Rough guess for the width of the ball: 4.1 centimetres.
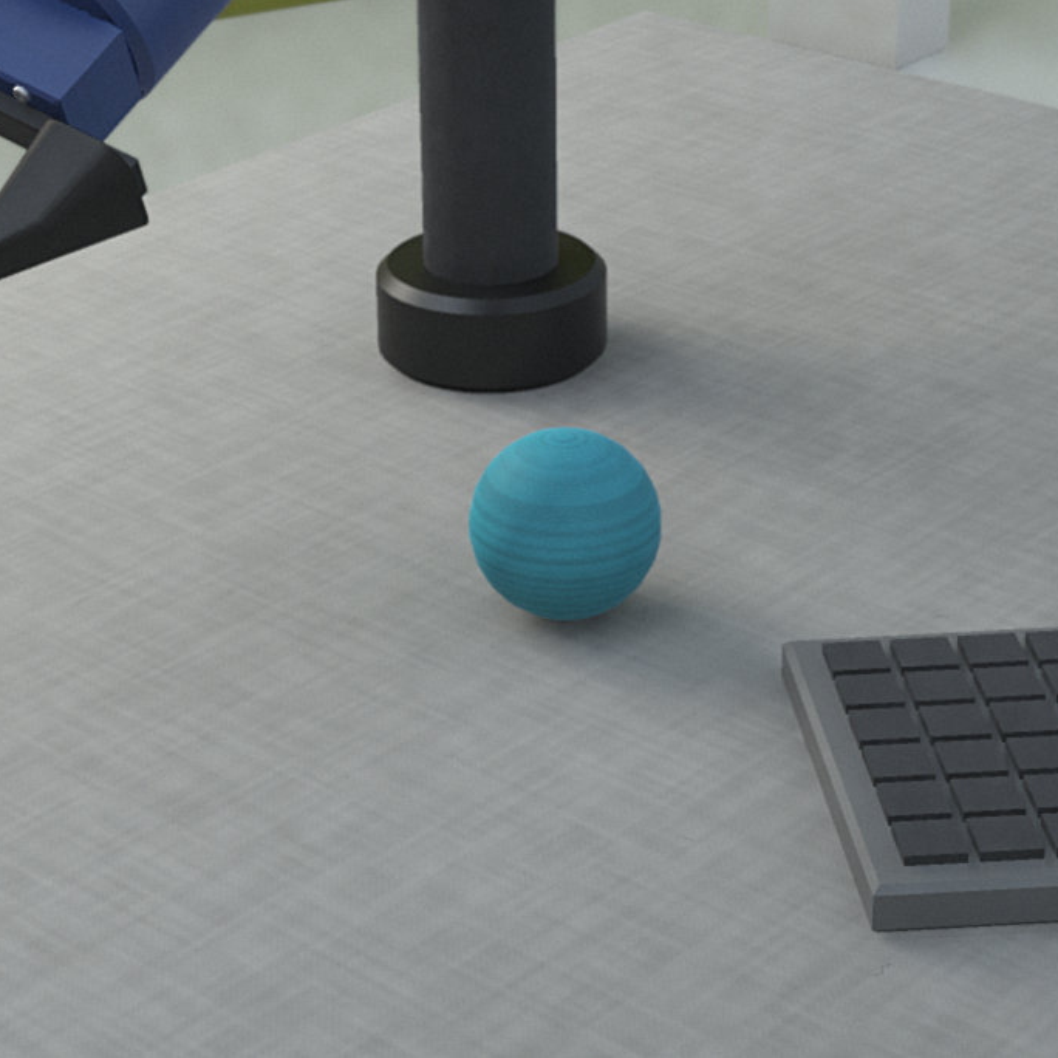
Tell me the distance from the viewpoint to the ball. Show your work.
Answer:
Real size: about 5.5 cm
Edge pixels: (469, 523), (661, 523)
Size in pixels = 661 - 469 = 192 px
Focal length: about 3210 px
Distance = focal length * real size / size in pixels = 3210 * 5.5 / 192 = 92.0 cm
